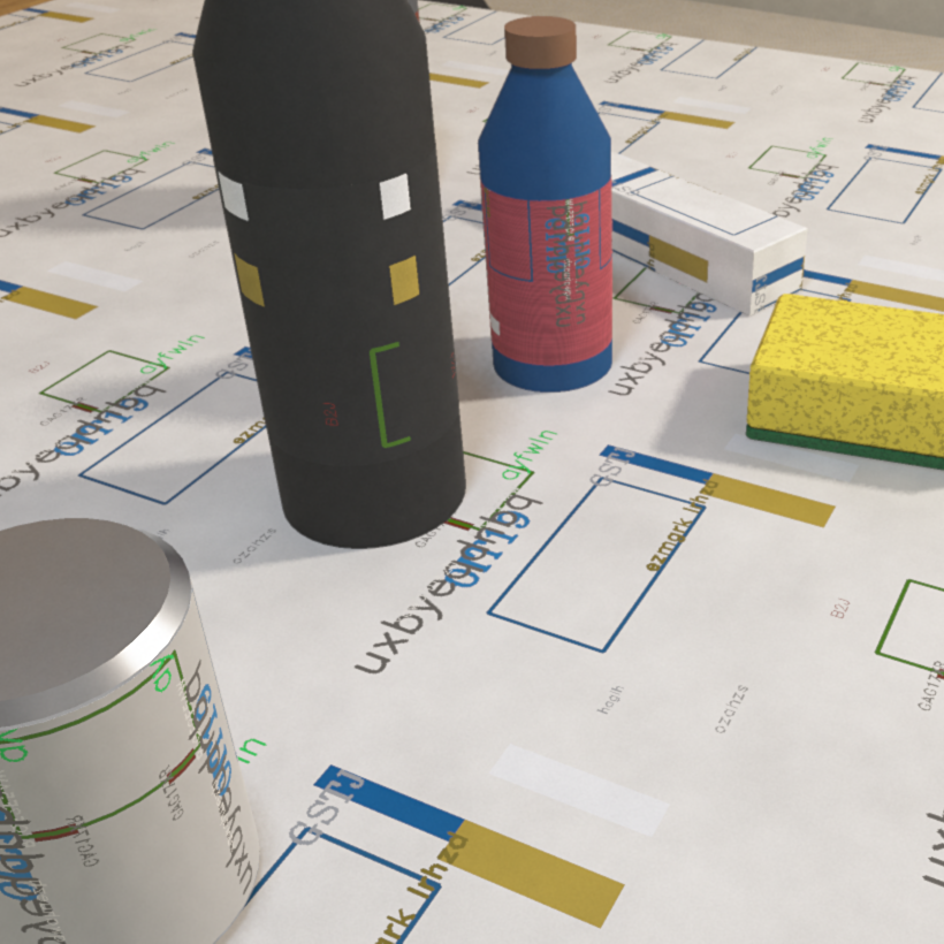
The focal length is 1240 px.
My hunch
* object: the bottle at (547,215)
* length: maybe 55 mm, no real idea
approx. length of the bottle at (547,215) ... 166 mm
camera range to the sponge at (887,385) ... 516 mm
